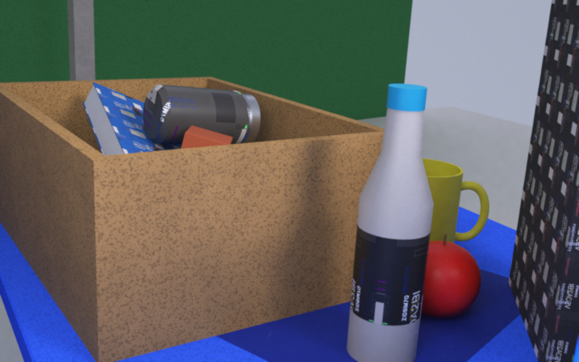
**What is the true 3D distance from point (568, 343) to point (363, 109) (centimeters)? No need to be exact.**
538

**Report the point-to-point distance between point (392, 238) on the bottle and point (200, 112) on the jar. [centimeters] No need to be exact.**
29

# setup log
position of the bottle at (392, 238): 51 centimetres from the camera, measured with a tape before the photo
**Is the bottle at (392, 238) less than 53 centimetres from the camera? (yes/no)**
yes

